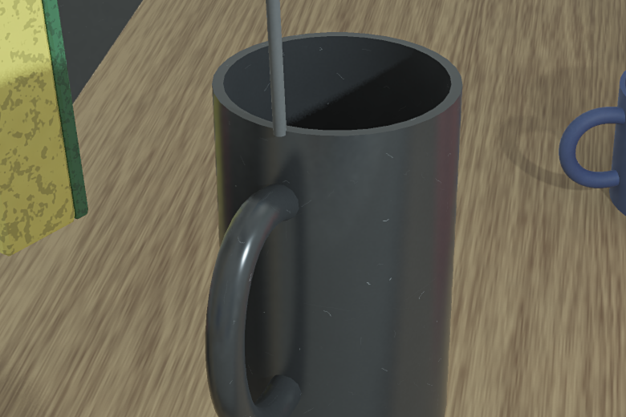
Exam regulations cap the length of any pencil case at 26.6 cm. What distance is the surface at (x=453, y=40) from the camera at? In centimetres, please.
104.4 cm

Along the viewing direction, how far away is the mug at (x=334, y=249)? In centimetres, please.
36.8 cm

